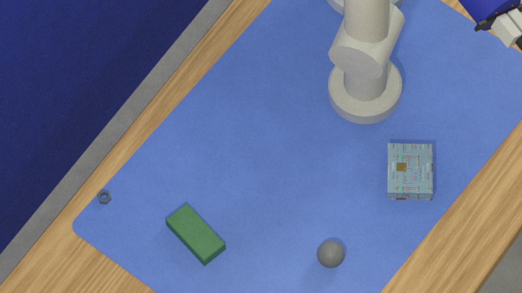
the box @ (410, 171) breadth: 0.07 meters
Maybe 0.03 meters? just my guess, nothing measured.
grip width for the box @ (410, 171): 0.07 meters
